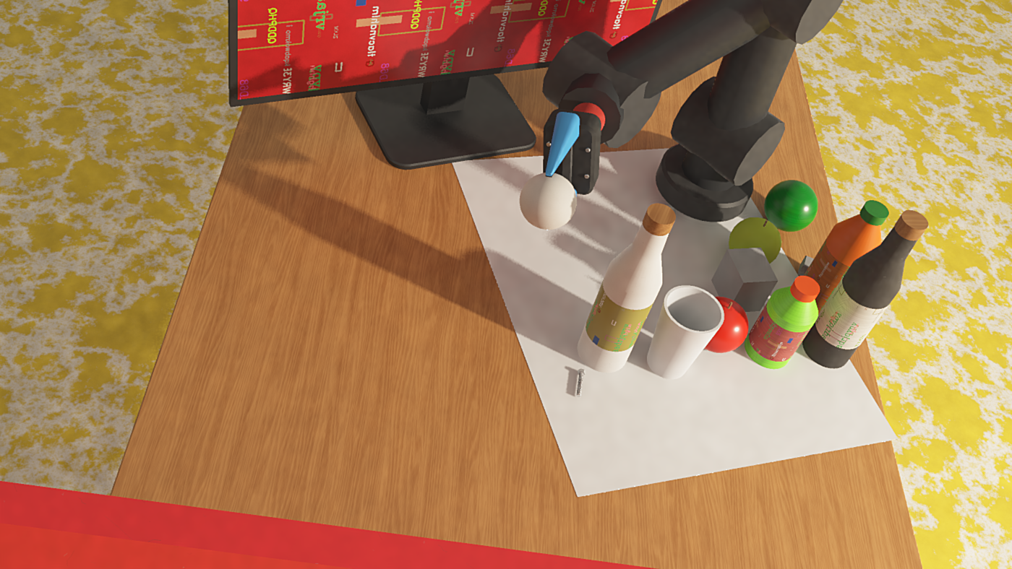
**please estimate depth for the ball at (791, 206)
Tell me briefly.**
136.1 cm or so.

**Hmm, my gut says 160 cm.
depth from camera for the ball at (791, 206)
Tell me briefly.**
136.1 cm, roughly.

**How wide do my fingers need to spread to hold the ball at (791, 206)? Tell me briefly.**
Somewhere near 6.8 cm.

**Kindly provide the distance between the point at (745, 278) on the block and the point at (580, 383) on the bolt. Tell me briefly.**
~25.5 cm

